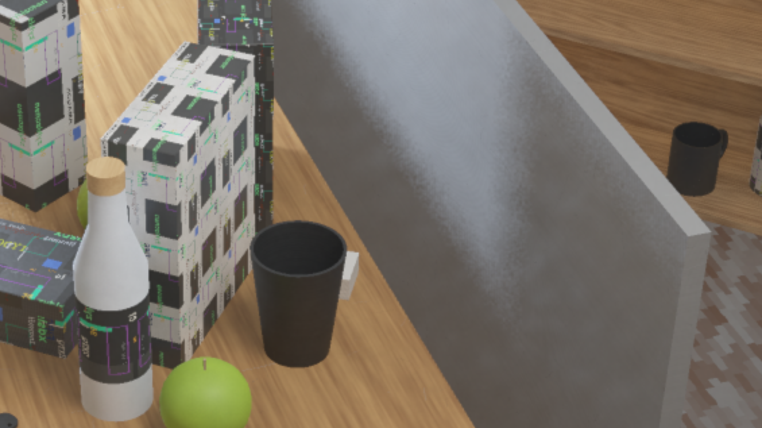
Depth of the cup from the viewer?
1.72 m, roughly.

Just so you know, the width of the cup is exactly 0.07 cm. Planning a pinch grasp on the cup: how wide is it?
That 0.07 cm doesn't fit this picture. I'd estimate 0.07 m.

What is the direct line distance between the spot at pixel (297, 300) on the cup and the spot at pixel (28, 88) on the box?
About 0.35 m, straight-line.

